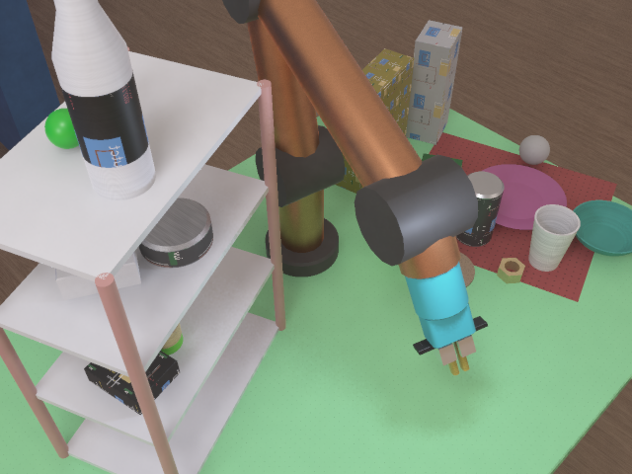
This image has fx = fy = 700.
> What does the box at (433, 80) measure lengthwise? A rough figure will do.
0.23 meters
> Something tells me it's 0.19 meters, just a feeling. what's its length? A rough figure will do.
0.23 meters
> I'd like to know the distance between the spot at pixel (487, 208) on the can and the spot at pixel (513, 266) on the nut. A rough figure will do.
0.11 meters
